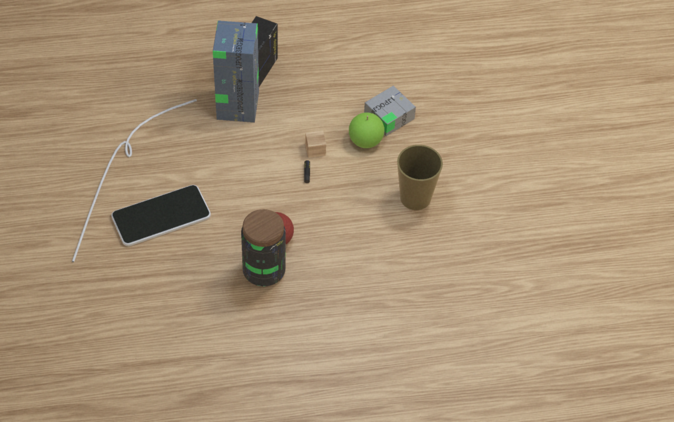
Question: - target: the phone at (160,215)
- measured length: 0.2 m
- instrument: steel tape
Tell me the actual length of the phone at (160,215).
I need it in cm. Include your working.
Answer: Physical size ≈ 20.0 cm (as stated)
Answer: 20.0 cm
